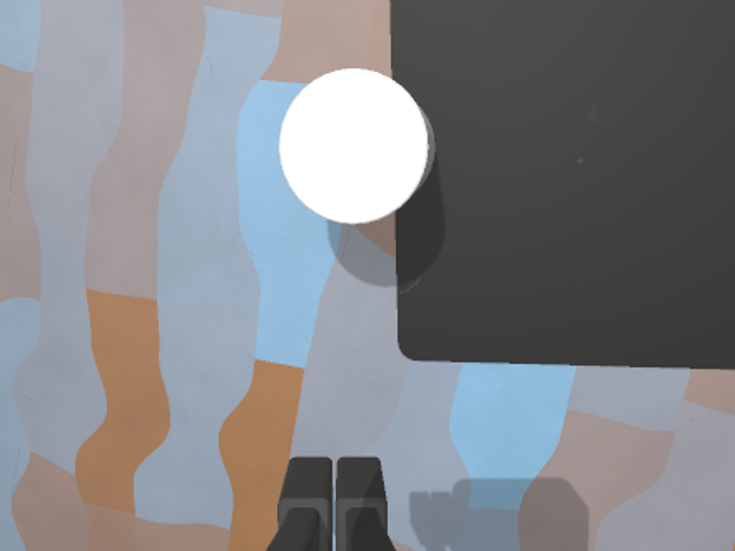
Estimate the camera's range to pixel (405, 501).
Its depth is about 32.1 cm.
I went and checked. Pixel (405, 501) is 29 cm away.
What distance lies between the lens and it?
From what you told me, 29 cm.
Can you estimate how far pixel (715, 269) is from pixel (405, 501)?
18.2 cm
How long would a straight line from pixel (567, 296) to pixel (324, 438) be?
14 cm
